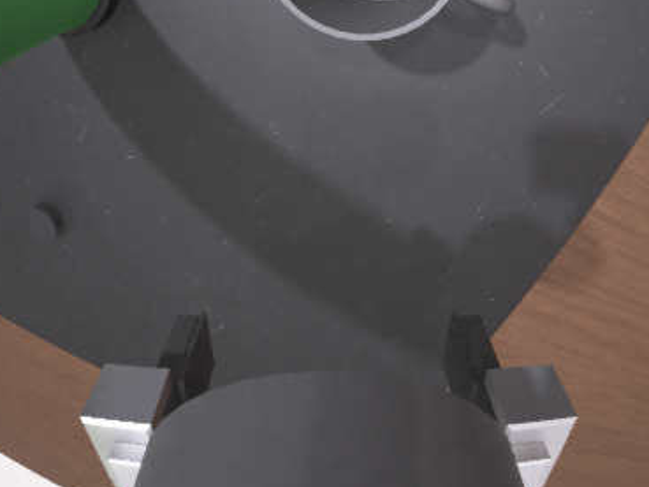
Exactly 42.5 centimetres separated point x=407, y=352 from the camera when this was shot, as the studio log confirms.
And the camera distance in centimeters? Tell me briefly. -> You said it's 42.5 centimetres.
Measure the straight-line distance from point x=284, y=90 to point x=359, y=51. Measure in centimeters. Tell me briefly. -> Straight line: 5.5 centimetres.
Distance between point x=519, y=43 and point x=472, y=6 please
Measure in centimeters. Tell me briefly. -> It comes to 3.6 centimetres.
